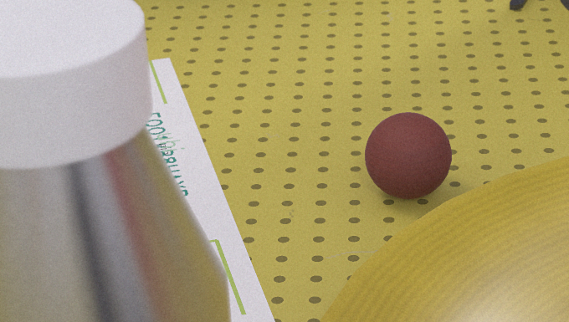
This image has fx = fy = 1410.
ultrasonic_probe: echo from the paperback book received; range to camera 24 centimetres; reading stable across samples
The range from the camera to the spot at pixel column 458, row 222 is 37.4 centimetres.
